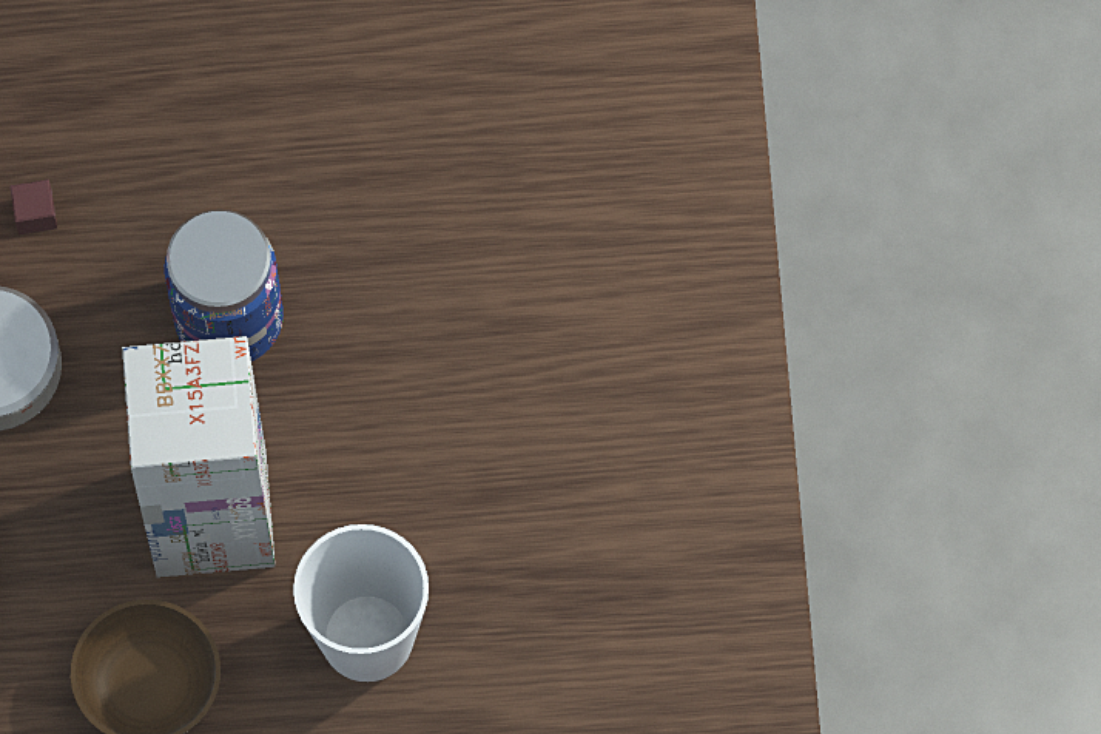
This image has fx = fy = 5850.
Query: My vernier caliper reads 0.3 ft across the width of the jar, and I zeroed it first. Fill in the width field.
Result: 0.3 ft
